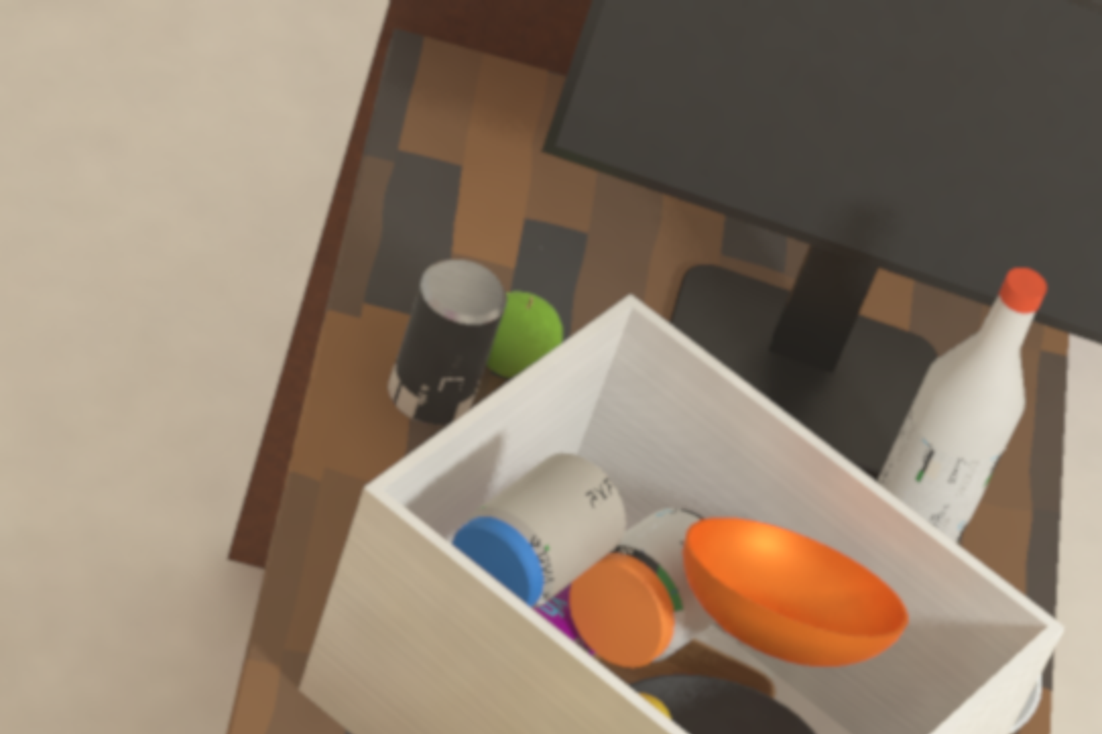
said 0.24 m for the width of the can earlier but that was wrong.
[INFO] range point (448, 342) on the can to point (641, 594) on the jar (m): 0.32
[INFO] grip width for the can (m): 0.06
